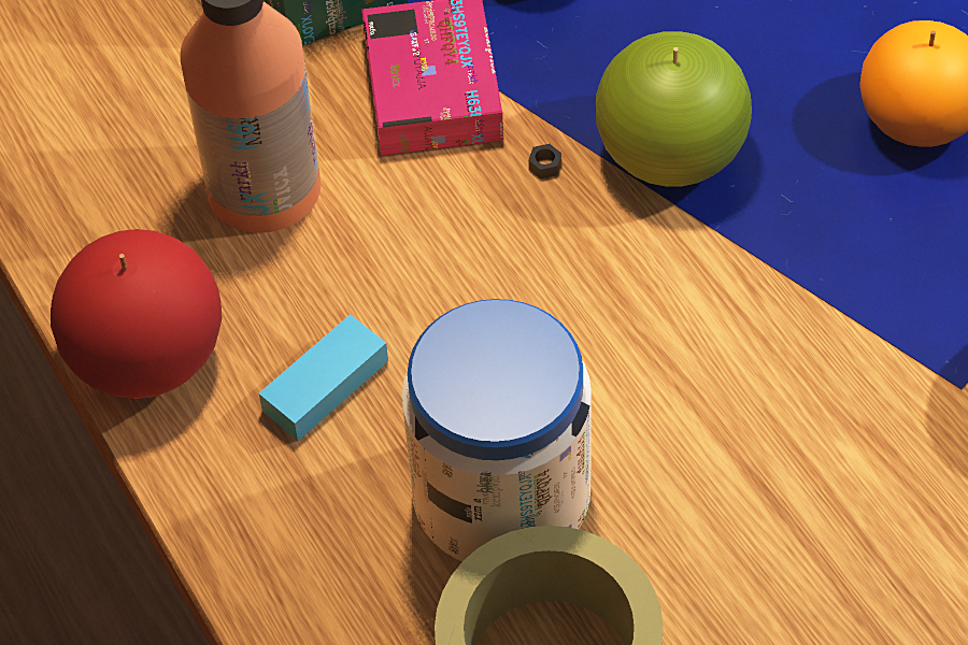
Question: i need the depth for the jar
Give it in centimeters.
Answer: roughly 104.9 centimeters

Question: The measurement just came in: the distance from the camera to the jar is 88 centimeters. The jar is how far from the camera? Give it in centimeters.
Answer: 88 centimeters

